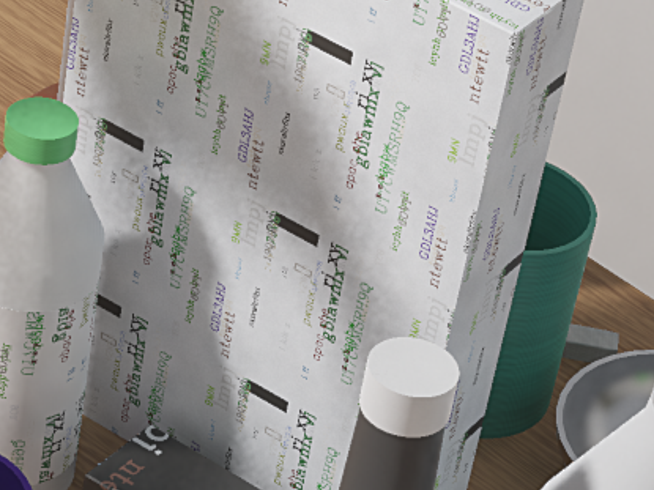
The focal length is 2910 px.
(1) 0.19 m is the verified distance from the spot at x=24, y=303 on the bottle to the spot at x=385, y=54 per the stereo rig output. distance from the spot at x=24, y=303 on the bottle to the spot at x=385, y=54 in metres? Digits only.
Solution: 0.19
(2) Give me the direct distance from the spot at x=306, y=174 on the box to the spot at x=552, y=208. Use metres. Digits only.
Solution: 0.21
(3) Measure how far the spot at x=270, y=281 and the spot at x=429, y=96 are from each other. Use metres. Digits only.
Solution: 0.13
